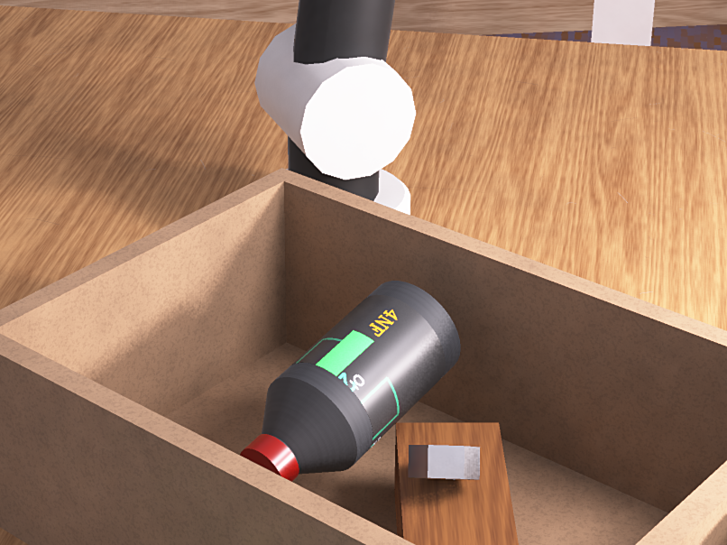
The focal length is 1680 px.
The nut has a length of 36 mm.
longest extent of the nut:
36 mm
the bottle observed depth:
894 mm
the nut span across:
16 mm
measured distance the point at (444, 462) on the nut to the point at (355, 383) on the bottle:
69 mm
